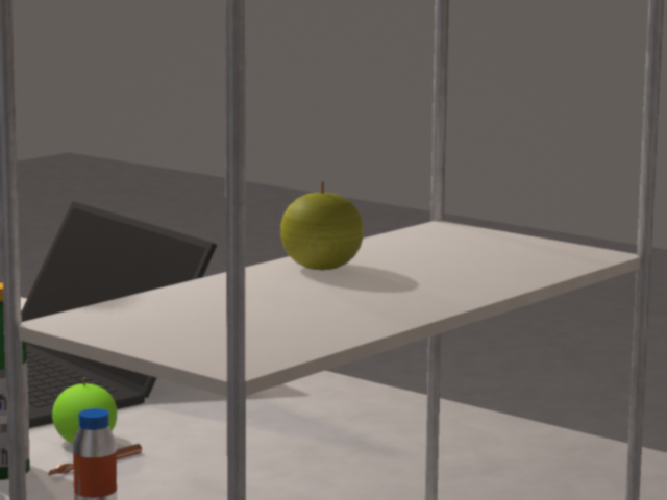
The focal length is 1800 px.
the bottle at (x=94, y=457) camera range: 1.79 m.
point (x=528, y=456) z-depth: 1.98 m.
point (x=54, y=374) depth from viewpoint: 2.22 m.
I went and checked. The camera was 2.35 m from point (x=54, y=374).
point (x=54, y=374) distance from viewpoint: 2.35 m.
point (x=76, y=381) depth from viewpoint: 2.32 m.
